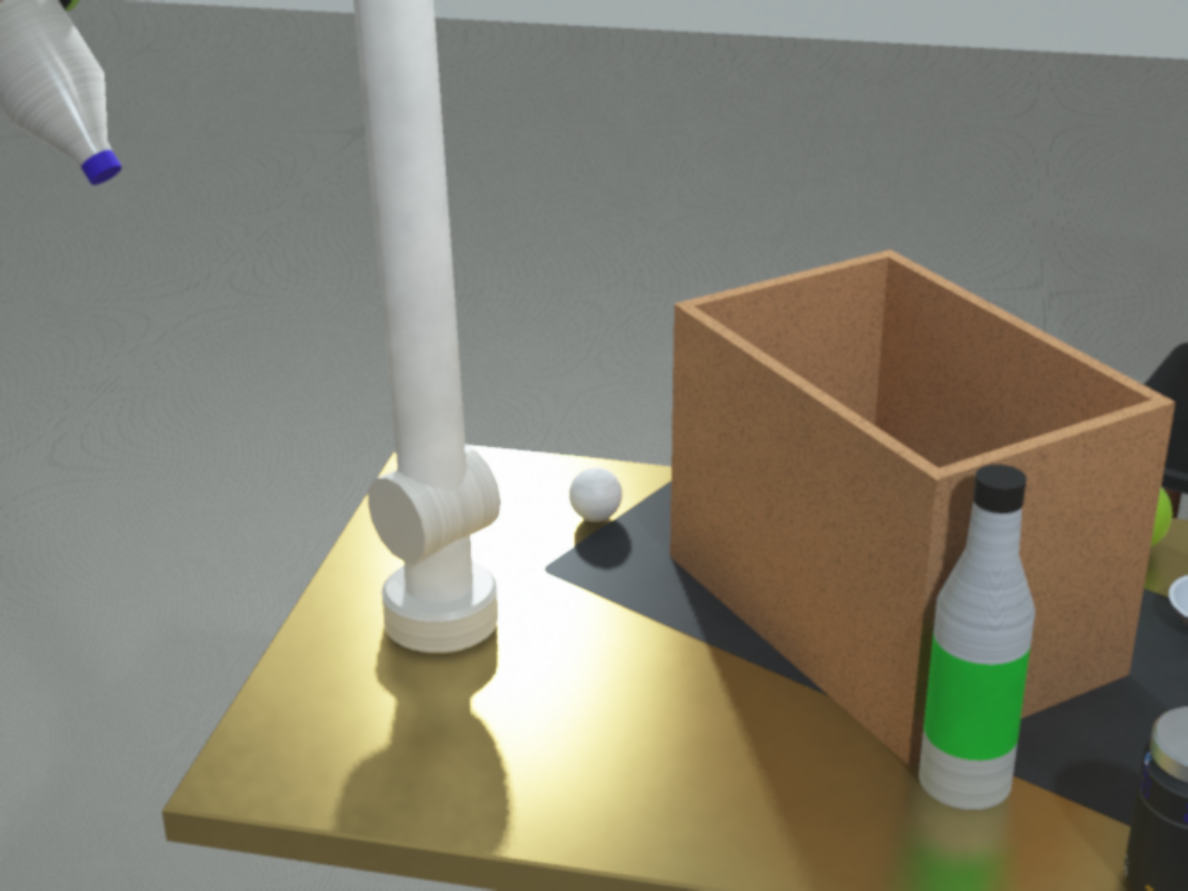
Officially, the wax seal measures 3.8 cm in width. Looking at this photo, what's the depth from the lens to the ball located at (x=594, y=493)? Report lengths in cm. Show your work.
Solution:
True span ≈ 4.4 cm
Opposite edges: (569, 485), (621, 503)
Apparent span = √((621 - 569)² + (503 - 485)²) = 55 px
Focal length ≈ 1800 px
Depth = focal length · true span / apparent span = 1800 · 4.4 / 55 = 144.0 cm
